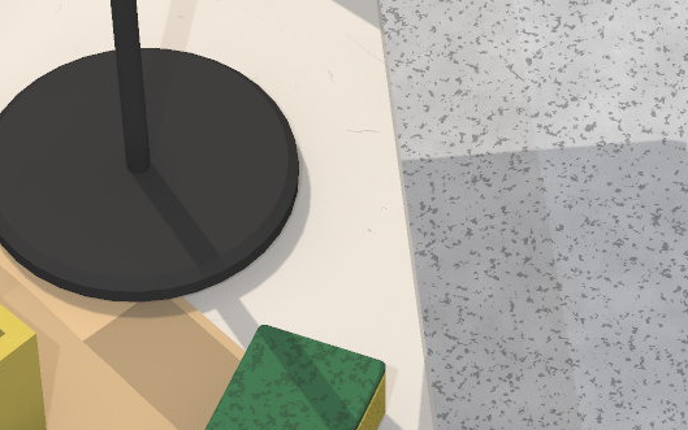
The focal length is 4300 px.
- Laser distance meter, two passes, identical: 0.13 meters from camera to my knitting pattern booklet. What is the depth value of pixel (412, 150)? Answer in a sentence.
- Pixel (412, 150) sits 3.03 meters from the camera.
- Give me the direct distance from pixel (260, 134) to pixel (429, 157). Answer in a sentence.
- A string stretched from pixel (260, 134) to pixel (429, 157) would measure 0.91 meters.
